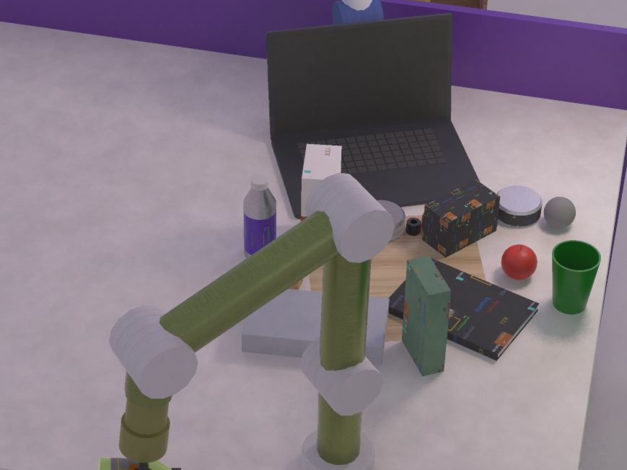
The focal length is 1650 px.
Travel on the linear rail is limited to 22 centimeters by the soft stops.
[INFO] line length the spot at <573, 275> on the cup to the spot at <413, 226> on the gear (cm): 34
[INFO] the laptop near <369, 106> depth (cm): 314
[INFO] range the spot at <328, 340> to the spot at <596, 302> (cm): 67
